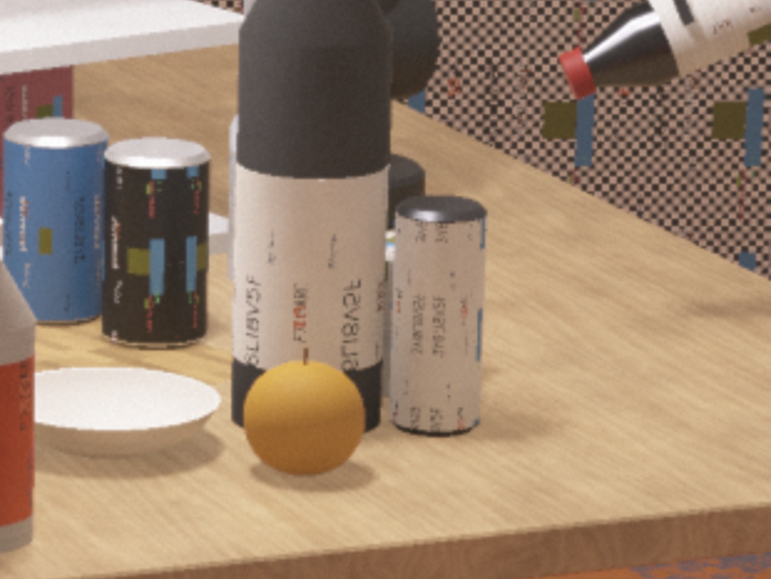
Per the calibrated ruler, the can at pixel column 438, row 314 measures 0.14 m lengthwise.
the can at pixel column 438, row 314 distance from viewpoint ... 2.56 m
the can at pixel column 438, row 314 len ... 0.14 m
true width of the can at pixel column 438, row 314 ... 0.05 m
